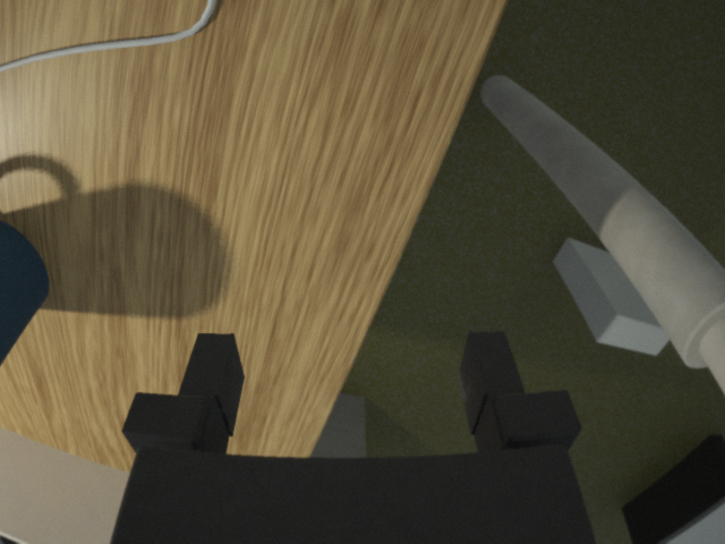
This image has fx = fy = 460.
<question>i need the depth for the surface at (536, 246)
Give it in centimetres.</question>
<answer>Approx. 126 cm</answer>
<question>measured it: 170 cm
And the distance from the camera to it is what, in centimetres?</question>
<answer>170 cm</answer>
